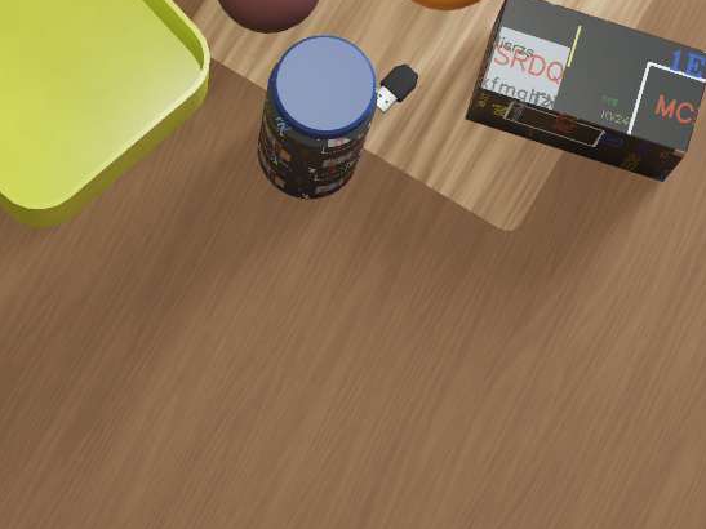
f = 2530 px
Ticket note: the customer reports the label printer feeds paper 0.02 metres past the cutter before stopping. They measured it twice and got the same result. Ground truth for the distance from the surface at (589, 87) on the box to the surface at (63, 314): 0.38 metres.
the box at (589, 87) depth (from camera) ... 1.67 metres
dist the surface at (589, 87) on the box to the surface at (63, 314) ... 0.38 metres
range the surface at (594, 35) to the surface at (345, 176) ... 0.19 metres
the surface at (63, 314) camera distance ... 1.69 metres
